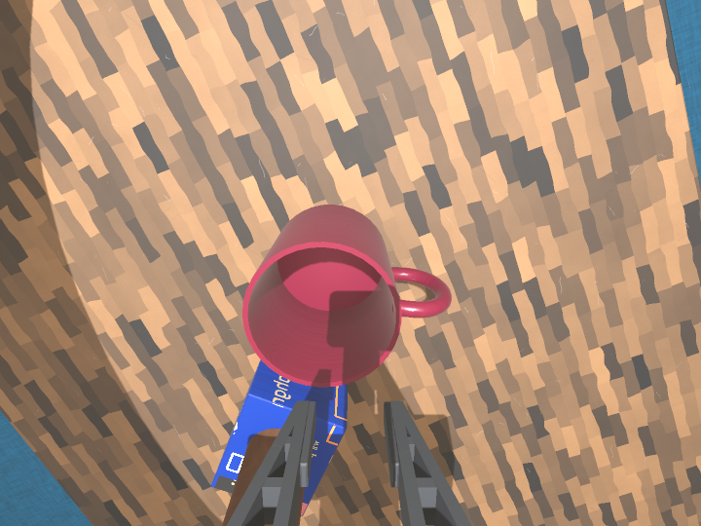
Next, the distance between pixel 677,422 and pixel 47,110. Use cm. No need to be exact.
56 centimetres.
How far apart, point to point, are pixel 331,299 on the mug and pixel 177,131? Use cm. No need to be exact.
17 centimetres.
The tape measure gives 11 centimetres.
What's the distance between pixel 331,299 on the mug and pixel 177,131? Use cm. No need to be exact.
11 centimetres.
